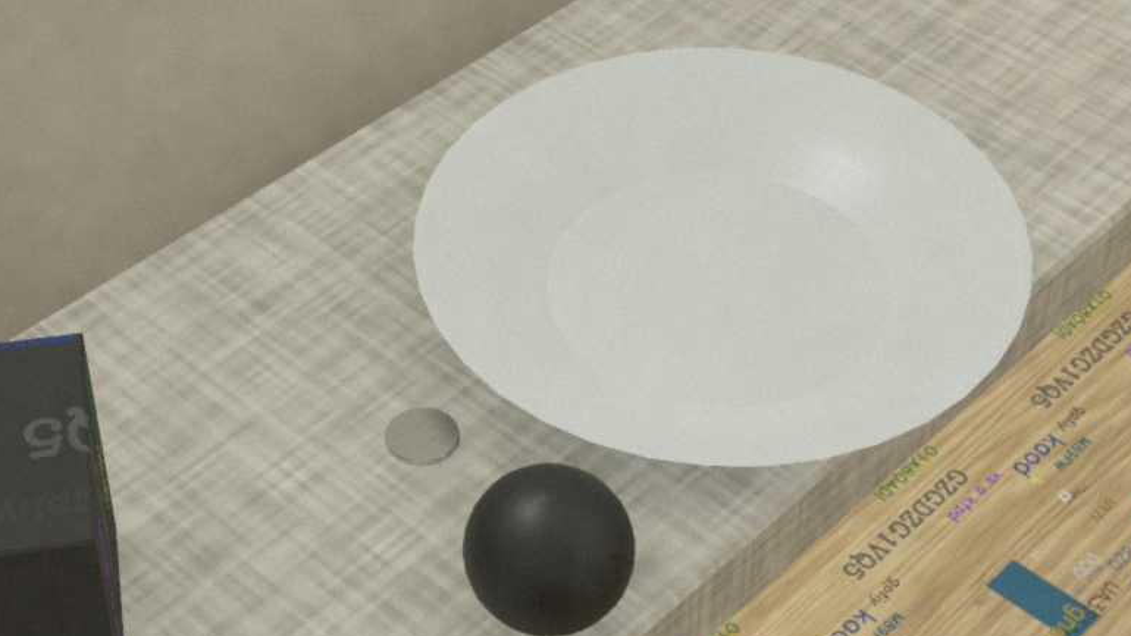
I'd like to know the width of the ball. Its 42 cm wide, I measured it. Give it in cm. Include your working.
42 cm can't be right, so I'll go by the picture.
Distance ≈ 60.7 cm
Edge pixels: (488, 488), (609, 610)
Span in the image = √((609 - 488)² + (610 - 488)²) = 172 px
Focal length ≈ 2500 px
Real span = distance · span in the image / focal length = 60.7 · 172 / 2500 = 4.2 cm
